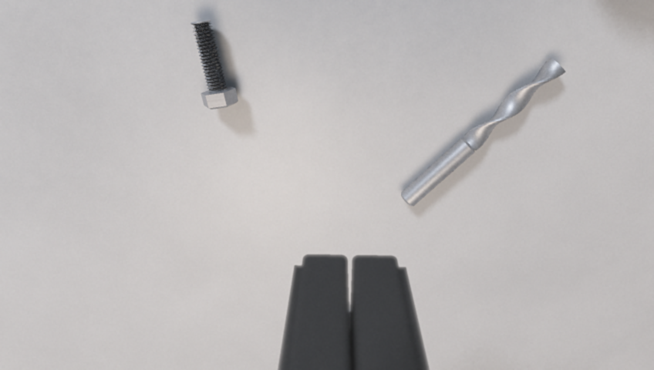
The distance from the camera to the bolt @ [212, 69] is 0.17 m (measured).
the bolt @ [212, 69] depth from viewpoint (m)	0.17
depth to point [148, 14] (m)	0.17
